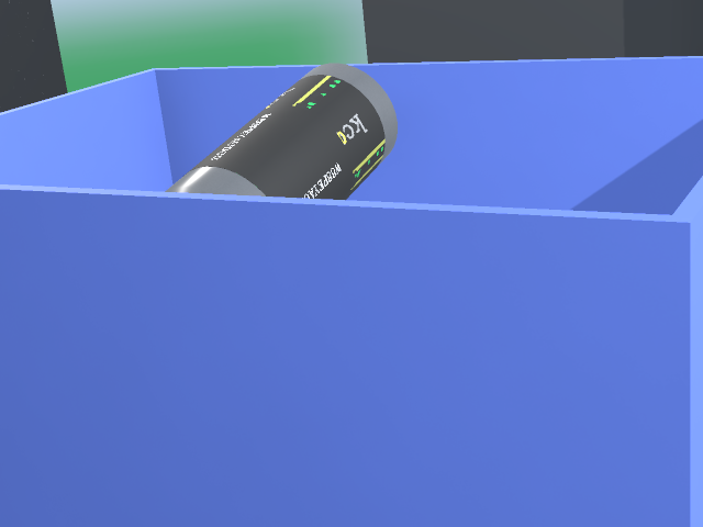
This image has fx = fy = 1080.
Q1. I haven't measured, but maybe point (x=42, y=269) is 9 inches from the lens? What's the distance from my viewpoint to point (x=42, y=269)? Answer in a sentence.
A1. In camera coordinates, point (x=42, y=269) has a depth of 16 inches.

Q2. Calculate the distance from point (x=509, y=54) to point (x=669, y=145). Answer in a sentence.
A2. Between point (x=509, y=54) and point (x=669, y=145), the distance is 10 inches.

